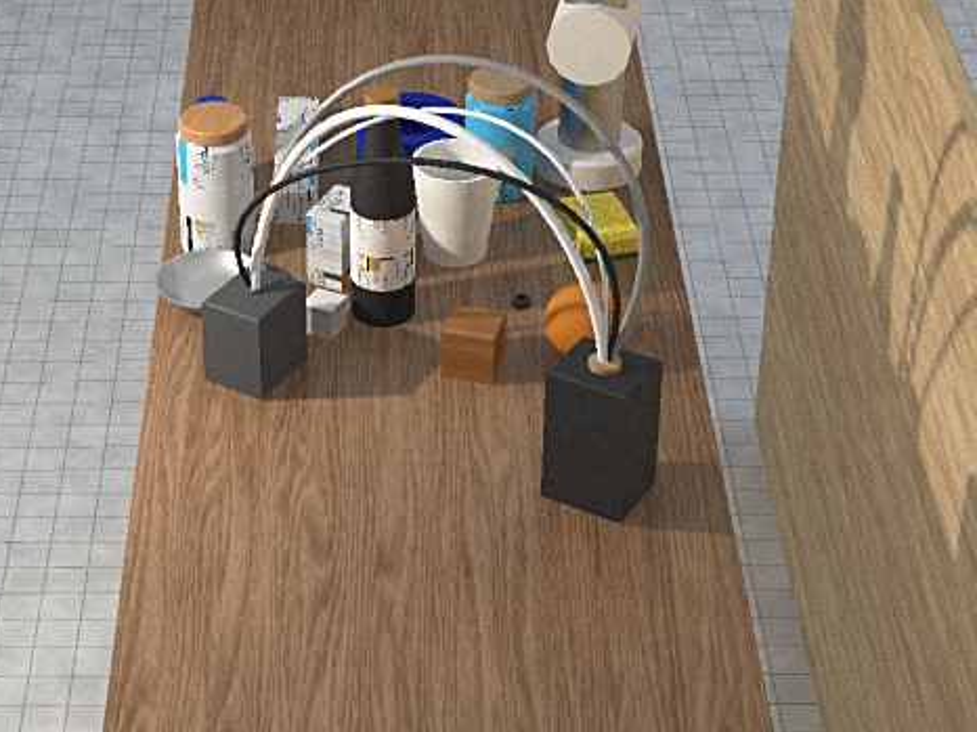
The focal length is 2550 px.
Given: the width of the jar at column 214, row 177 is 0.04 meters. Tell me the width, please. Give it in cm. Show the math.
Actual size = 4.0 cm (given)
So the width is 4.0 cm.
